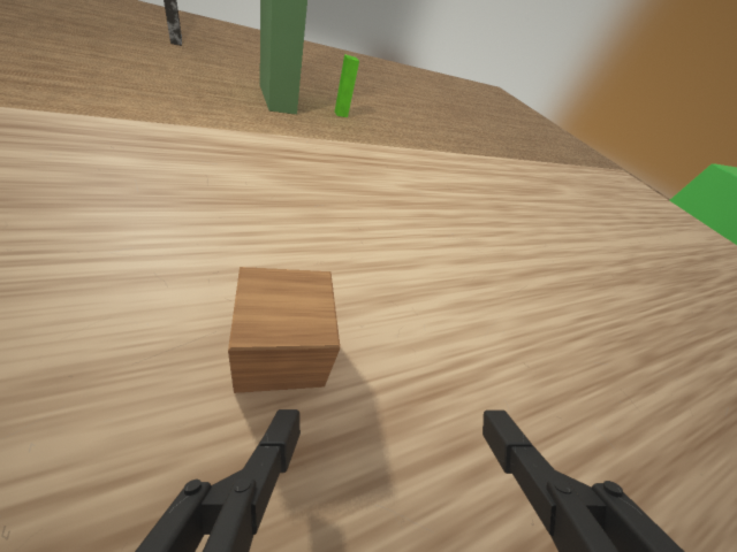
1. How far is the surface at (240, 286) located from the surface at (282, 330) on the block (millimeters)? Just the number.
34
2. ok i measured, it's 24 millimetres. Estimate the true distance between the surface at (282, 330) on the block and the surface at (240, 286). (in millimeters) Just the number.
24
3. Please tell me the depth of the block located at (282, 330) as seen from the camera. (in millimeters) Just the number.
103
